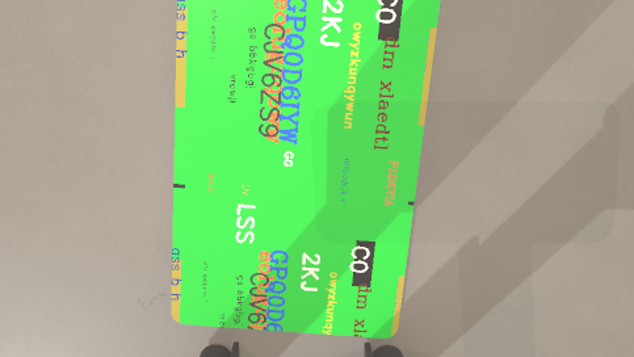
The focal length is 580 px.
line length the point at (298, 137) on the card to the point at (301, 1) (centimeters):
2.8
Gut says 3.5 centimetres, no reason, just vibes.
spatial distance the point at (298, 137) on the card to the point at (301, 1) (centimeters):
2.8
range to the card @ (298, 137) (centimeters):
12.6
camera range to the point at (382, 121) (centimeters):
12.5
